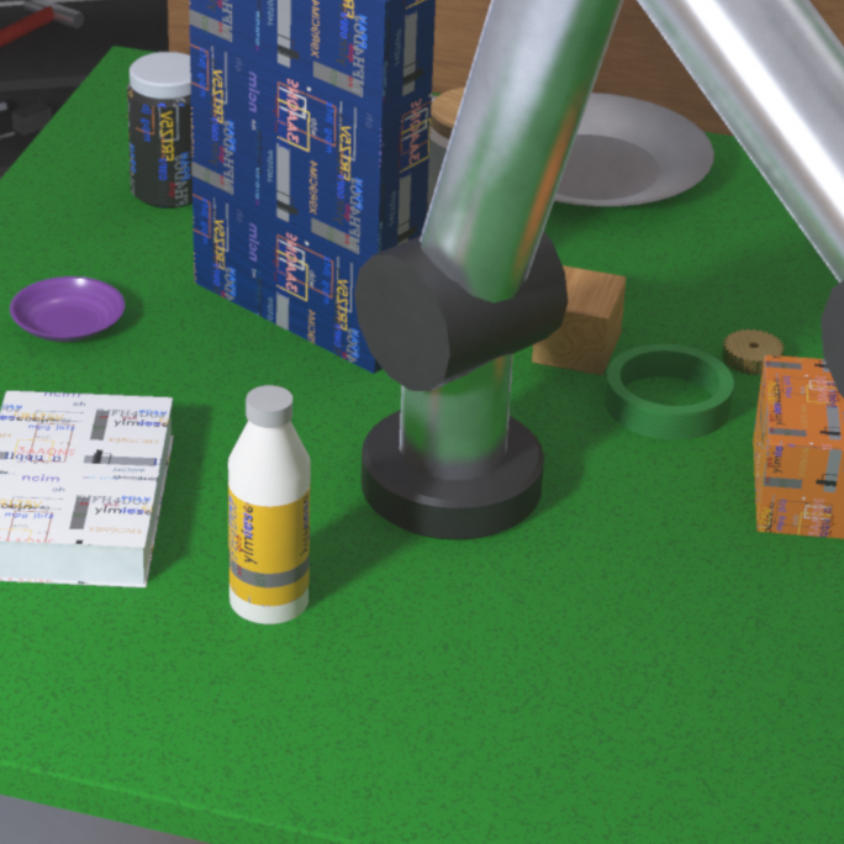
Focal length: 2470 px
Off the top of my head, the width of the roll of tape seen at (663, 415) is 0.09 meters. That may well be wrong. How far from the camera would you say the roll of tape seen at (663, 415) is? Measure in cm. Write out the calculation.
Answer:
True size ~ 9.3 cm
Edges: (605, 384), (731, 398)
Size in the image = sqrt((731 - 605)**2 + (398 - 384)**2) = 127 px
Depth = focal length * true size / size in the image = 2470 * 9.3 / 127 = 180.9 cm
